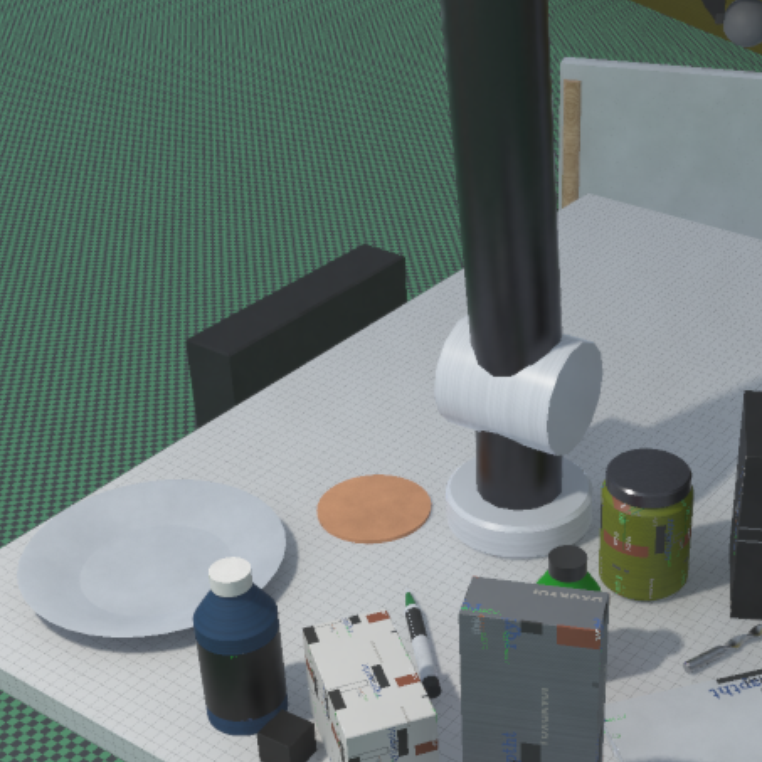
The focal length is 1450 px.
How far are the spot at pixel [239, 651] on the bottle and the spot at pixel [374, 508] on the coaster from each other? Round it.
31 cm
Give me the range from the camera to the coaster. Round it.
133 cm
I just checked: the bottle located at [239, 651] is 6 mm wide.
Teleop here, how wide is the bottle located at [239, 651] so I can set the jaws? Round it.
I think there's been a mix-up: it looks like 6 cm, not 6 mm.
